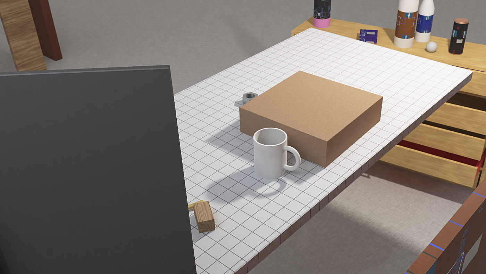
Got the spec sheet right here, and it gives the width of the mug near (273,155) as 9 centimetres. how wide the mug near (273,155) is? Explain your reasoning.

True size ≈ 9.0 cm (your figure)
Answer: 9.0 cm
